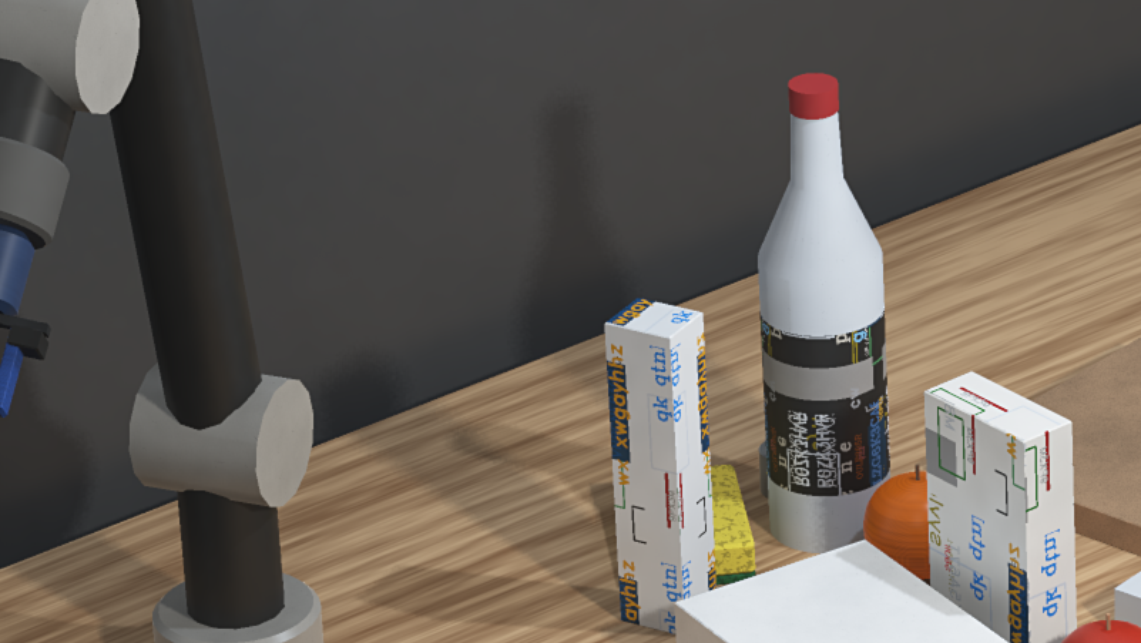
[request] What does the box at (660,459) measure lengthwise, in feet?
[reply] About 0.7 feet.
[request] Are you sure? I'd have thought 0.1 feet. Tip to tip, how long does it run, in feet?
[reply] About 0.7 feet.
